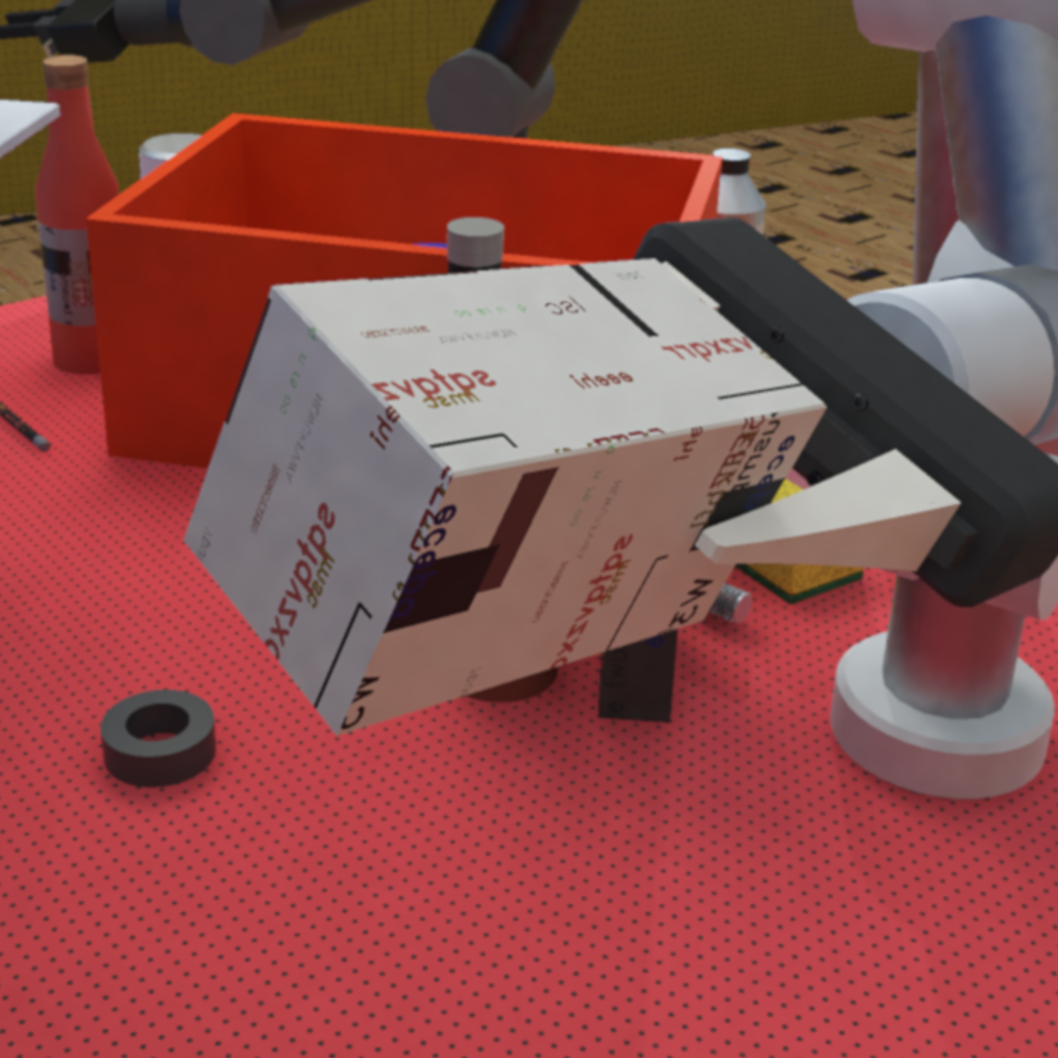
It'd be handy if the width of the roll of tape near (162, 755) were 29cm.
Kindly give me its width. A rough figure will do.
6cm.

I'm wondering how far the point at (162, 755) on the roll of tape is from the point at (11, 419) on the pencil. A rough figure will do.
43cm.

